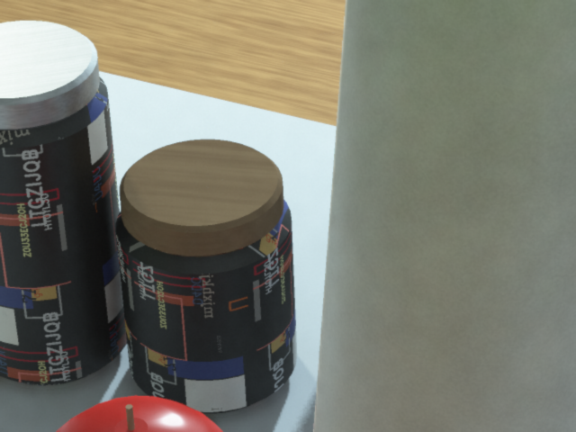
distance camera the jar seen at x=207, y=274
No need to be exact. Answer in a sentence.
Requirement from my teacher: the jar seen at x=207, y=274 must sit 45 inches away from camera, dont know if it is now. That's 32 inches.
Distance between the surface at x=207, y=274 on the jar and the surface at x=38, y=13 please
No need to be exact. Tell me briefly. Approximately 76 inches.
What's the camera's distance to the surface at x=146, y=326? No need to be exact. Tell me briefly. Roughly 34 inches from the viewpoint.
